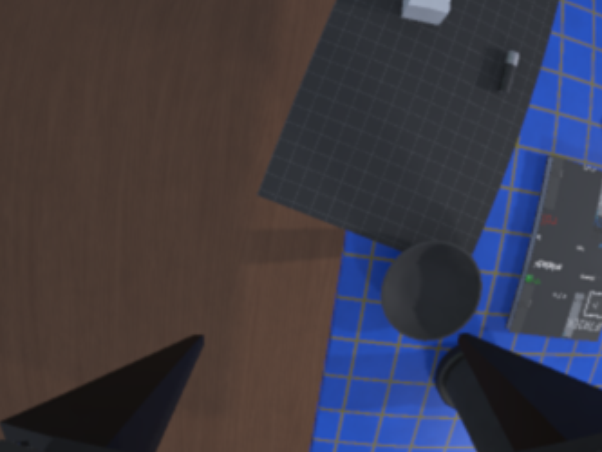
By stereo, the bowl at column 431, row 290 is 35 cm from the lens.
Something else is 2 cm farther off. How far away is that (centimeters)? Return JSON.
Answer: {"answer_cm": 37}
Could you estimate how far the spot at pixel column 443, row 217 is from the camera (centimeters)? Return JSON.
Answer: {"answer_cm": 34.3}
